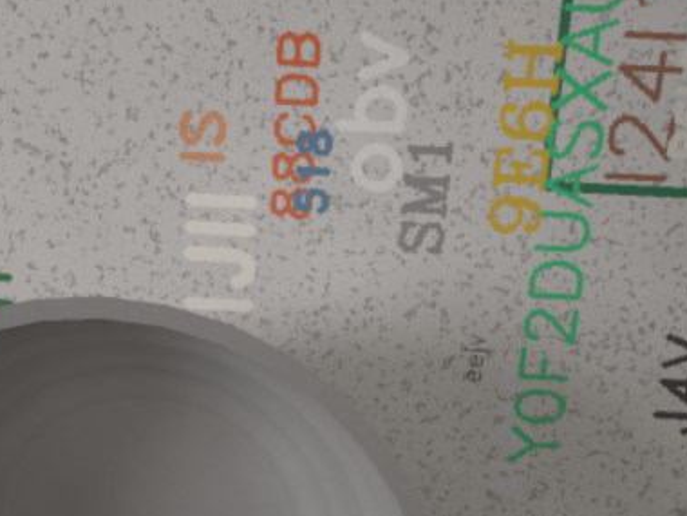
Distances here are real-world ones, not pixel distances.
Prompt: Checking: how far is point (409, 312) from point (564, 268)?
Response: I'd say 0.028 meters.

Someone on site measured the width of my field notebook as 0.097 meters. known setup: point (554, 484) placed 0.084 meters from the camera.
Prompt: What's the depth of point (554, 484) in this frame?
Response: The answer is 0.084 meters.

